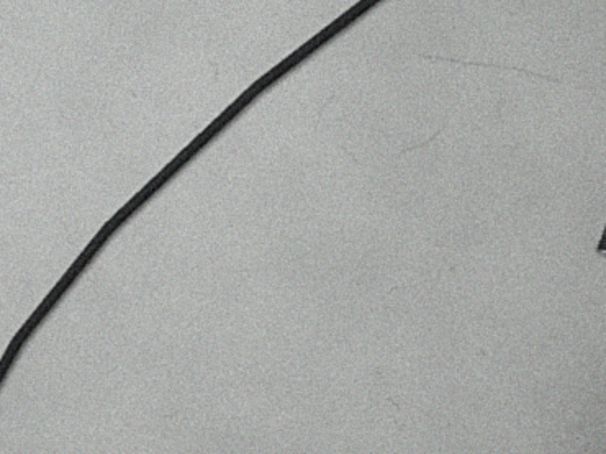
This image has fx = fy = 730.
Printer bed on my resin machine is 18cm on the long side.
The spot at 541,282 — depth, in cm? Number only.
30.5
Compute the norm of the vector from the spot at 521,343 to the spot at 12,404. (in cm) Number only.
21.3
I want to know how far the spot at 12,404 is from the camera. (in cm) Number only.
29
